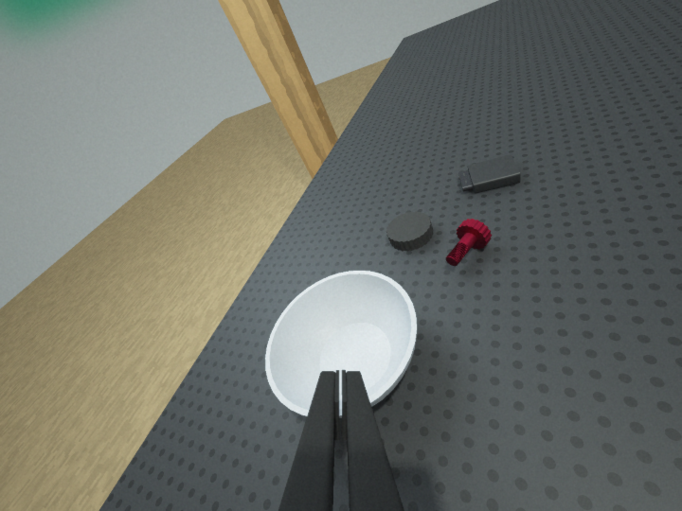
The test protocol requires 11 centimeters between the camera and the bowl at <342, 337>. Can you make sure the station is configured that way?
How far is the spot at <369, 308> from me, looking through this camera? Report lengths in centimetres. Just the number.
22.3
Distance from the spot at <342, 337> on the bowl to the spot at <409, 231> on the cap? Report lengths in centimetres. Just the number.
10.7
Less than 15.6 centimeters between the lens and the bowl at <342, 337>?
no
